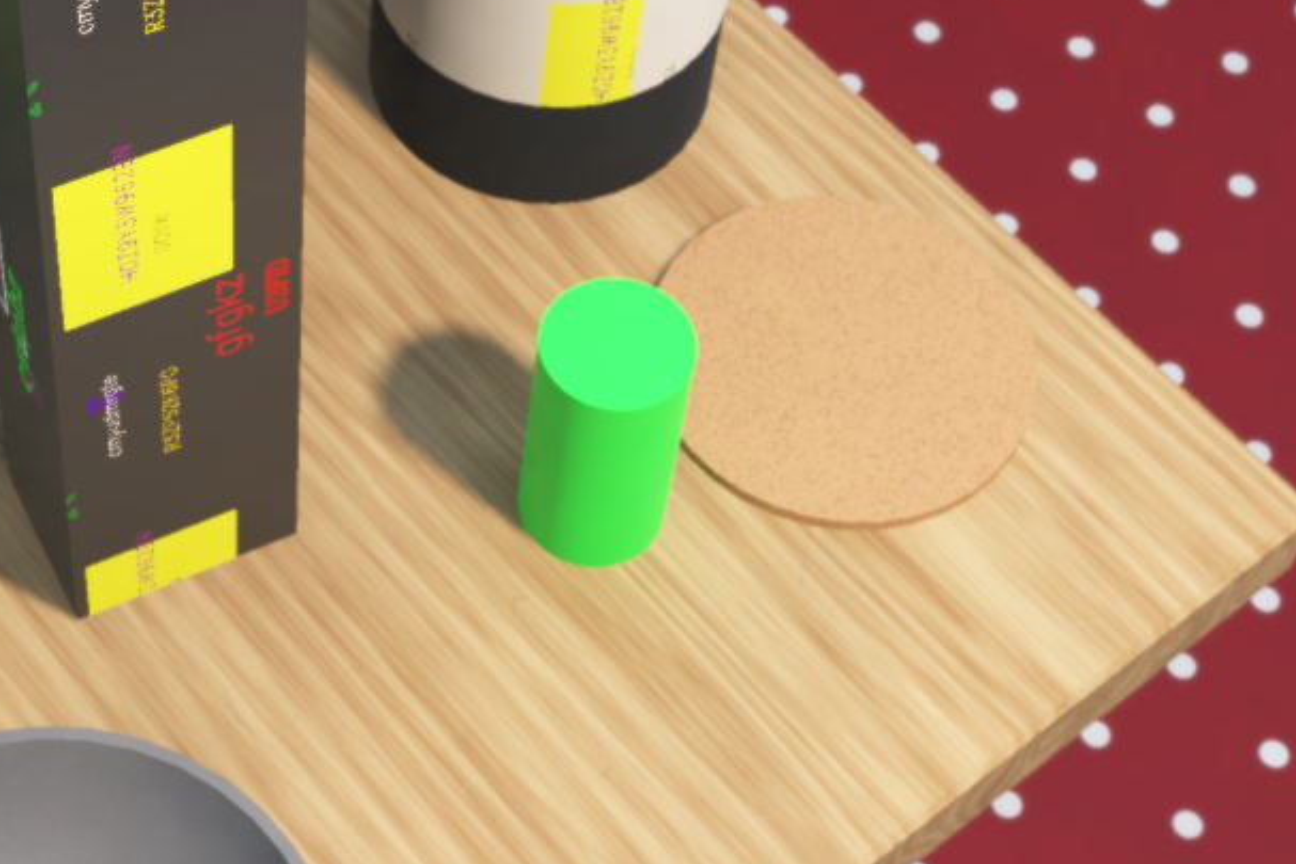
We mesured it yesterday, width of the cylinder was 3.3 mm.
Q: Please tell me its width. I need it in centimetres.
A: Roughly 3.3 cm. The 3.3 mm figure must have the wrong number or unit.
